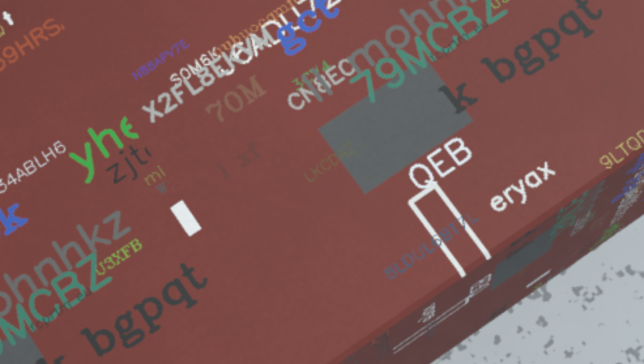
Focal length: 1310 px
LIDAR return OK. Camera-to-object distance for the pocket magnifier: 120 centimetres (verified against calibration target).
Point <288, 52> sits 19.6 centimetres from the camera.
